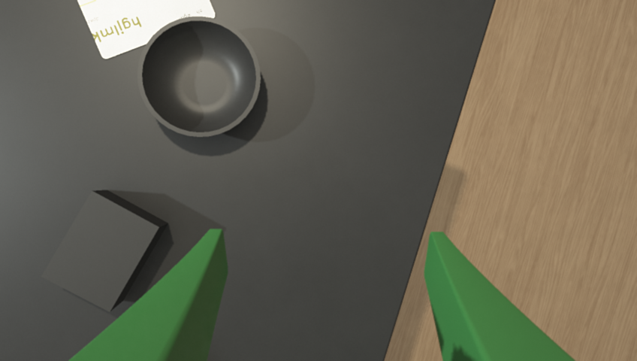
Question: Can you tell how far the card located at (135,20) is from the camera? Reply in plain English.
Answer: The depth of the card located at (135,20) is 13.1 in.

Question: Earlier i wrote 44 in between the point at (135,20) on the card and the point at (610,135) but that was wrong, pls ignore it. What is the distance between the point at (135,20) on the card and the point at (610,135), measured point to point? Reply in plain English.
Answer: The Euclidean distance from the point at (135,20) on the card to the point at (610,135) measures 41.9 in.

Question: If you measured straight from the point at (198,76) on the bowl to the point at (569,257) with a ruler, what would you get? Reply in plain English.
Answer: The segment joining the point at (198,76) on the bowl and the point at (569,257) has a length of 38.8 in.

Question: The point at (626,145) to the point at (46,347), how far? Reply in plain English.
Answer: The segment joining the point at (626,145) and the point at (46,347) has a length of 45.8 in.

